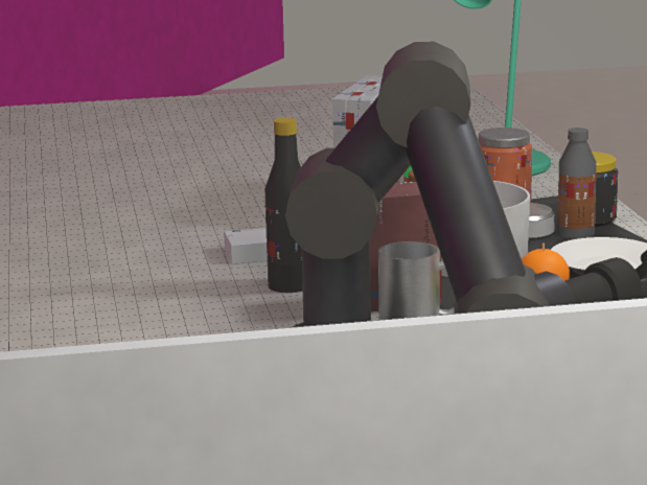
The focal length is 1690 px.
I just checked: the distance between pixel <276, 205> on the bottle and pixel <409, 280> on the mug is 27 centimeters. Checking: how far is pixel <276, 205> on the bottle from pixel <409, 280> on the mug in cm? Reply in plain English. A straight line from pixel <276, 205> on the bottle to pixel <409, 280> on the mug would be 27 cm long.
